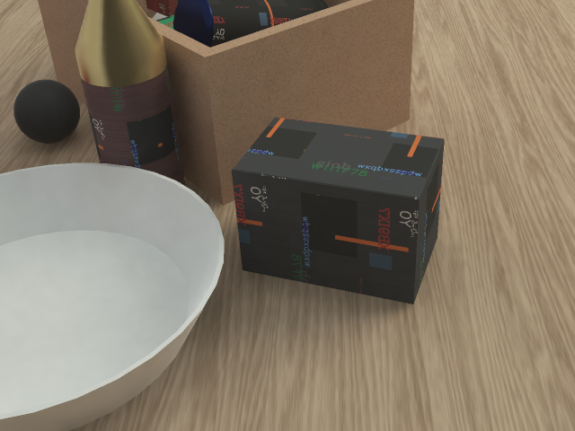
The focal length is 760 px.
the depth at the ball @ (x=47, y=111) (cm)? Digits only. 64
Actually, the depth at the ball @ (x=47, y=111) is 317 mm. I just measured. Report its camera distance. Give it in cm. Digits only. 31.7
